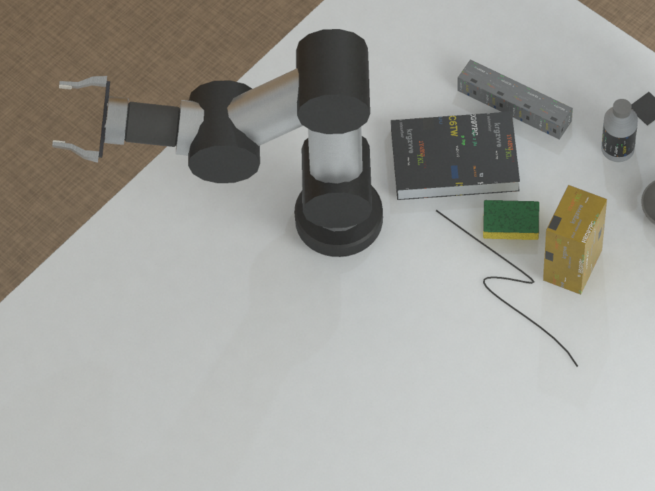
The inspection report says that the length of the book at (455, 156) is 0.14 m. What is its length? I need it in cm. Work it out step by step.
Actual span = 14.0 cm (given)
Answer: 14.0 cm
